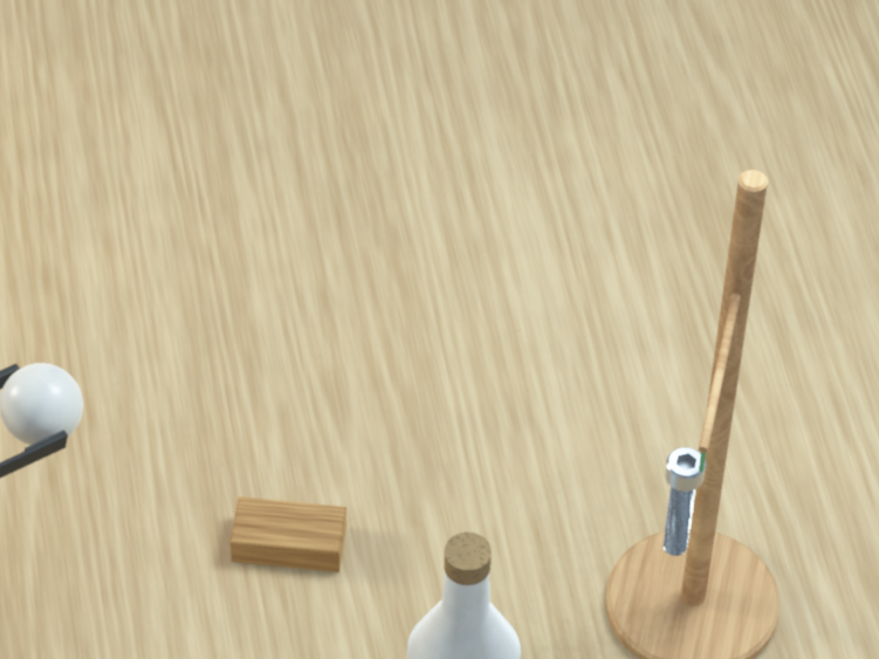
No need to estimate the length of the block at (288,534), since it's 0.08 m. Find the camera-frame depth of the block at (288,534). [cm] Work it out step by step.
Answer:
Physical span = 8.0 cm (given)
Edge pixels: (233, 528), (343, 539)
Apparent span = √((343 - 233)² + (539 - 528)²) = 111 px
Focal length ≈ 3100 px
Distance = focal length · physical span / apparent span = 3100 · 8.0 / 111 = 223.4 cm
